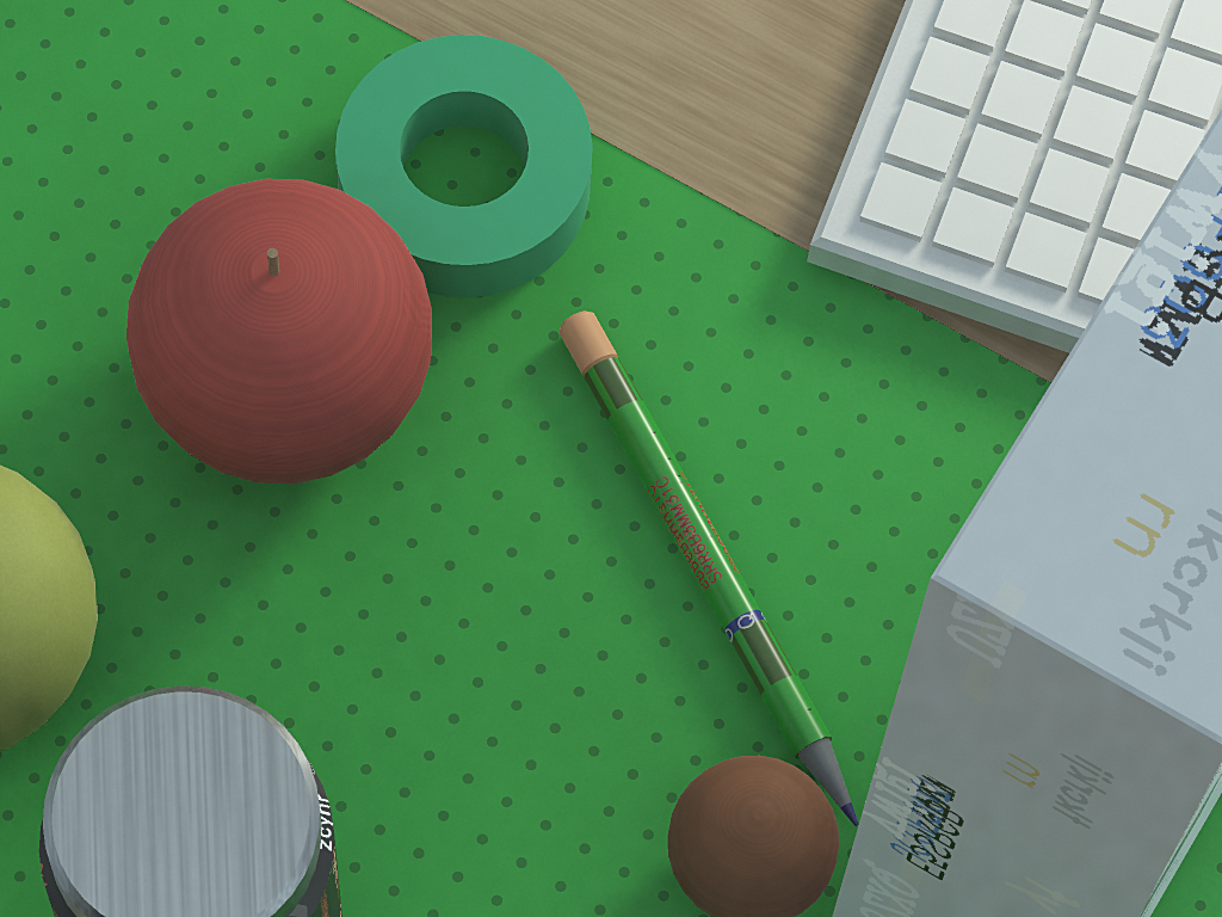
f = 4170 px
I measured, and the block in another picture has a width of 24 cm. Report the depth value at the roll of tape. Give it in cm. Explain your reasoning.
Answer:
True size ≈ 6.6 cm
Edges: (386, 59), (559, 257)
Apparent size = √((559 − 386)² + (257 − 59)²) = 263 px
Depth = focal length × true size / apparent size = 4170 × 6.6 / 263 = 104.6 cm
